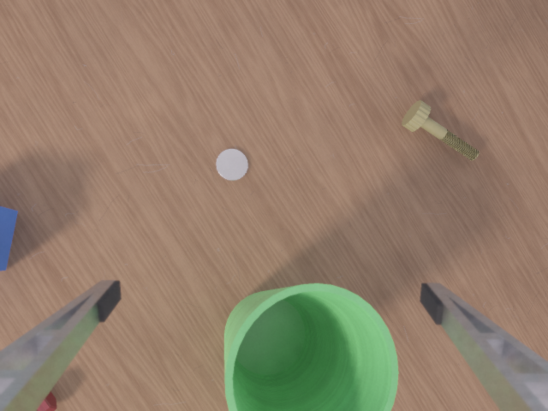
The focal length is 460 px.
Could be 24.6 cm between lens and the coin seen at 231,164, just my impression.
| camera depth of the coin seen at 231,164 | 27.2 cm |
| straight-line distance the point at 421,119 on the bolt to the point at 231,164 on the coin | 12.2 cm |
